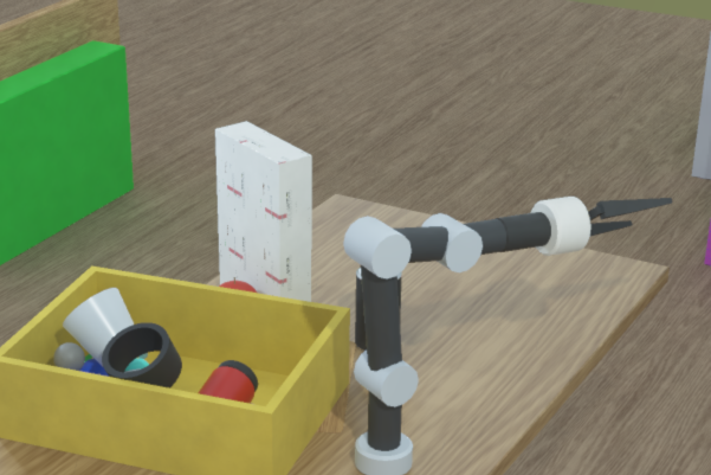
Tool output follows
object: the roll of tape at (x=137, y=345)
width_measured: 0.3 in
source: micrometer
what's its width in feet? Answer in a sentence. I think there's been a mix-up: it looks like 0.3 ft, not 0.3 in.
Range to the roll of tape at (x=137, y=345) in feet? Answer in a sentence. I'd estimate 6.5 ft.
